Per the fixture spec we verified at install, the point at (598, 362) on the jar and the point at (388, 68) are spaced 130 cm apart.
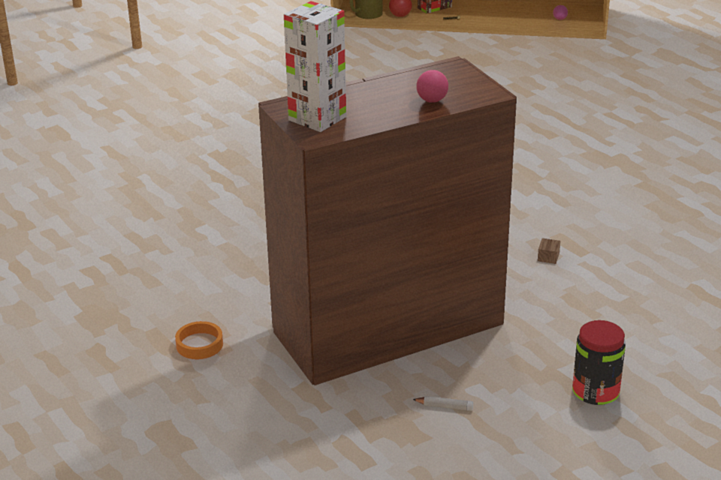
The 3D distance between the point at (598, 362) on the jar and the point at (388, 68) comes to 130 cm.
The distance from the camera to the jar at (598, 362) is 204 cm.
